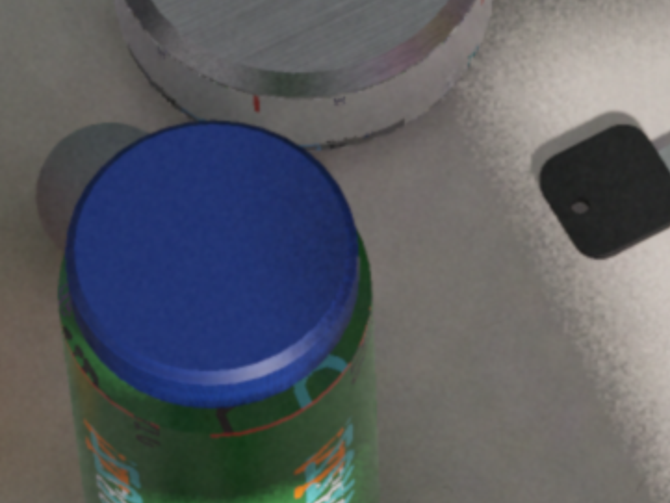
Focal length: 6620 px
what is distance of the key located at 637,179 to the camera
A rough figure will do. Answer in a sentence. The key located at 637,179 sits about 146 cm away.
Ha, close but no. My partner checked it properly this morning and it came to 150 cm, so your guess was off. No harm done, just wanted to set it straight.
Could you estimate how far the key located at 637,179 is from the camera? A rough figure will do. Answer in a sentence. The depth is 150 cm.
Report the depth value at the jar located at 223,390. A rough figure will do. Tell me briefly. 132 cm.
